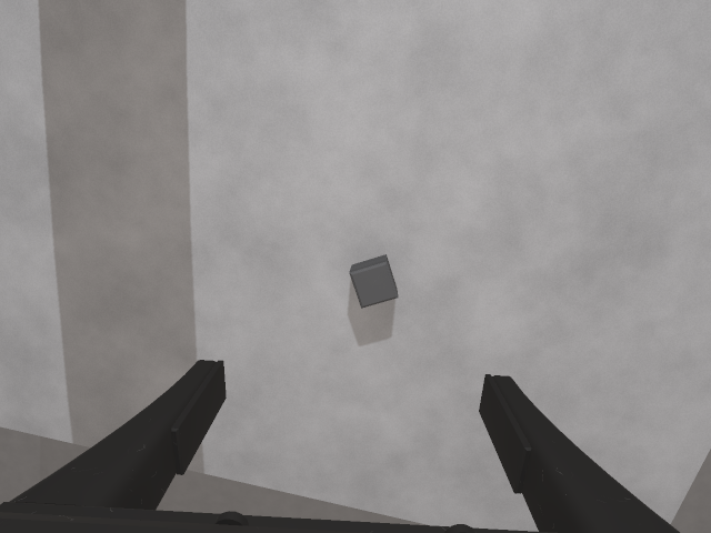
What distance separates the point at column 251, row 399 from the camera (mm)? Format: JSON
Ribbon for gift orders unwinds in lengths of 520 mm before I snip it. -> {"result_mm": 258}
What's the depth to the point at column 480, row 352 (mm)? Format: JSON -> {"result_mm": 239}
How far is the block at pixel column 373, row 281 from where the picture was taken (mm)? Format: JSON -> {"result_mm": 210}
